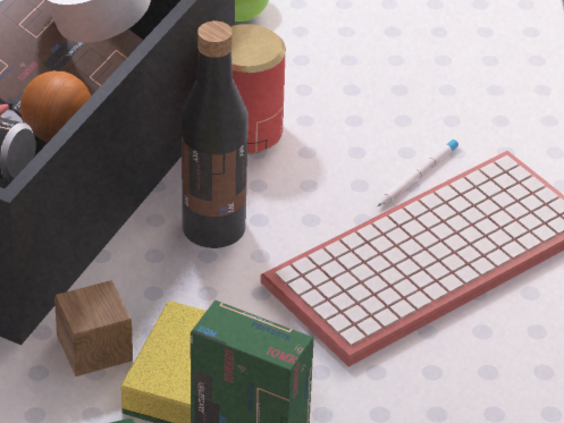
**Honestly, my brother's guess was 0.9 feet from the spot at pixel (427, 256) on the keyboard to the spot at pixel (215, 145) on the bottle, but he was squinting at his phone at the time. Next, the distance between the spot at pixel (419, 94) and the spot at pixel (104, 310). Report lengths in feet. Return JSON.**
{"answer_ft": 1.6}

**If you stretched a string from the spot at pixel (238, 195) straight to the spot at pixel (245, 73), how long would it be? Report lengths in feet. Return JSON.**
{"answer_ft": 0.4}

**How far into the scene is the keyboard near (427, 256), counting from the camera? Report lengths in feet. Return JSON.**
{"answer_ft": 6.1}

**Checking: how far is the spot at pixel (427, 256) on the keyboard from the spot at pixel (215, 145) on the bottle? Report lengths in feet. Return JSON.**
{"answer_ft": 0.7}

